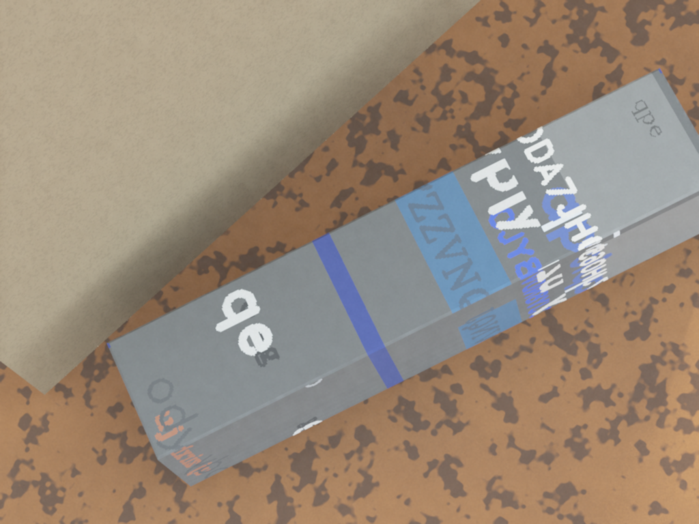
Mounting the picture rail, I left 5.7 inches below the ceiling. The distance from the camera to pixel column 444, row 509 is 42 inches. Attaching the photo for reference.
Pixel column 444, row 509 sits 42 inches from the camera.
